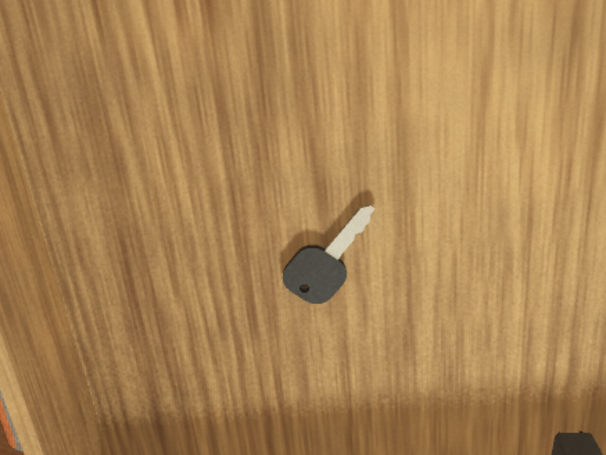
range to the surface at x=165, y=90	21.9 centimetres
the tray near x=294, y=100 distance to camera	21.9 centimetres
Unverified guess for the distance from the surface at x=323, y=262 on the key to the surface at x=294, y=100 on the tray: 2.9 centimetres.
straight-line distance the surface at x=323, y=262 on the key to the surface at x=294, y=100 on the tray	6.3 centimetres
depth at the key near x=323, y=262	24.3 centimetres
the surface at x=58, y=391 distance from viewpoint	24.8 centimetres
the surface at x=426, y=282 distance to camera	24.9 centimetres
